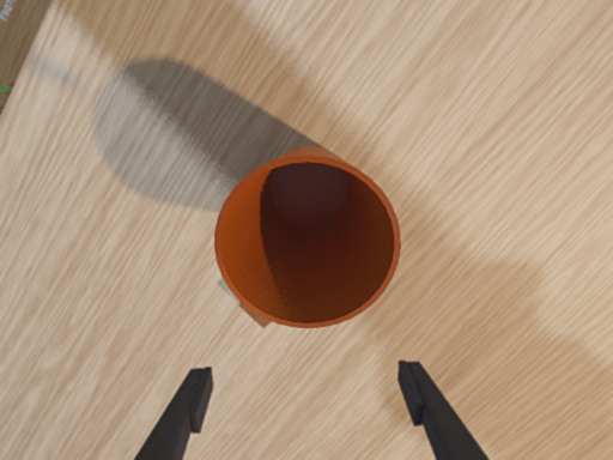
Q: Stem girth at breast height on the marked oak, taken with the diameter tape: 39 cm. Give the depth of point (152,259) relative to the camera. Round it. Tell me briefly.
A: It's roughly 33 cm from the lens.
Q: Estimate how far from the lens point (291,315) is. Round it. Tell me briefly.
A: Looks like 22 cm.
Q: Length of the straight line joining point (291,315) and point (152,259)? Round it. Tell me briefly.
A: Just about 16 cm.
